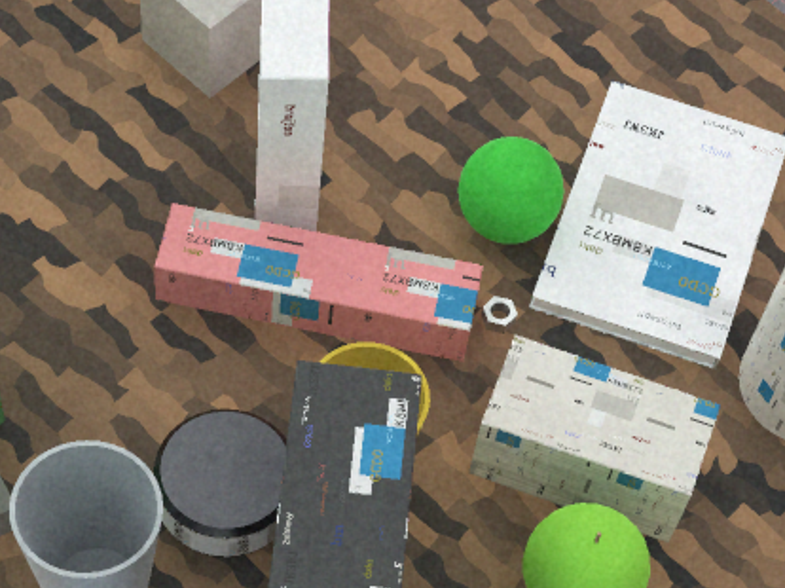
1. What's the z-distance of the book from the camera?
About 1.3 m.
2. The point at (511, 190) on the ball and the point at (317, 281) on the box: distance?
About 0.13 m.
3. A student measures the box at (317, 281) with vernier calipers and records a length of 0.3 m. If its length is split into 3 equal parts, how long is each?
0.1 m.
